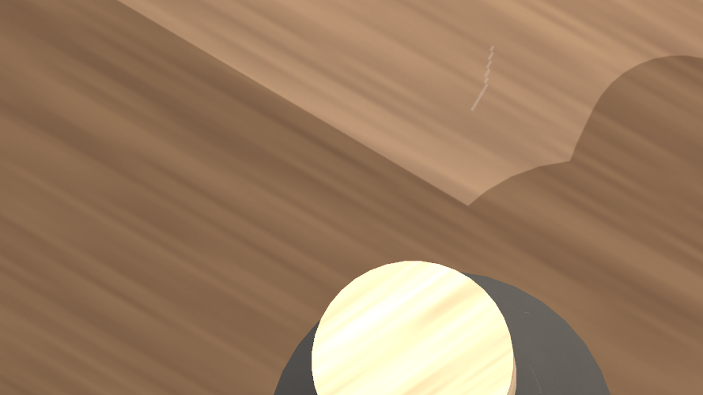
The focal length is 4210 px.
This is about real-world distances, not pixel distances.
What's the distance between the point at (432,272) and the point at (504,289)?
roughly 89 mm
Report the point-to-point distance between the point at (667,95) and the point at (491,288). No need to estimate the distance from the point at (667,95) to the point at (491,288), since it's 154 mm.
154 mm
